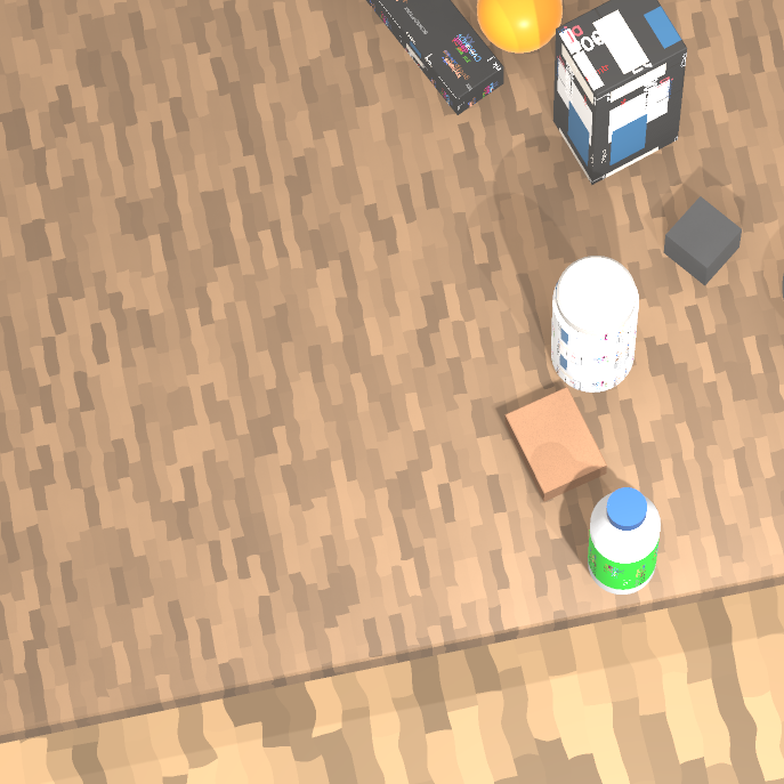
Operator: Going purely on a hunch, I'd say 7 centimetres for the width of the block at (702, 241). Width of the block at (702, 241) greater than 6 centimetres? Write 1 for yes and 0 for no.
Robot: 0
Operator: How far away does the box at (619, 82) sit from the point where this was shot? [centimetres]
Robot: About 336 centimetres.
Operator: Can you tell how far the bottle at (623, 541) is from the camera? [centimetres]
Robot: About 332 centimetres.
